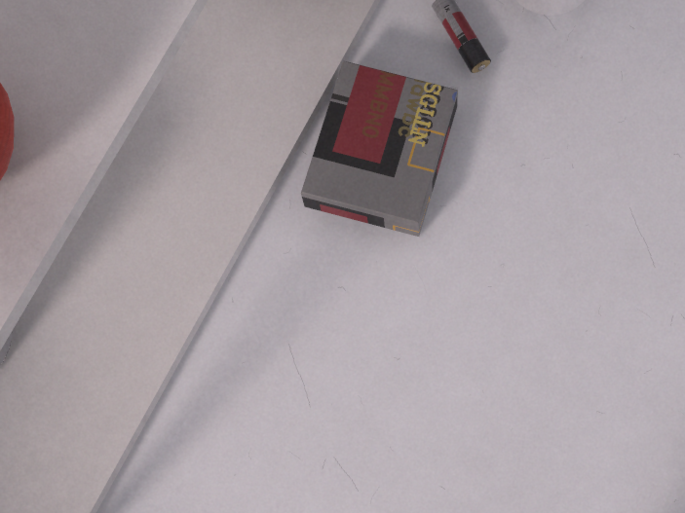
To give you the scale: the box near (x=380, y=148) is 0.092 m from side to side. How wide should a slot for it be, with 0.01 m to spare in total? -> 0.102 m
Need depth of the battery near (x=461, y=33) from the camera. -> 1.209 m
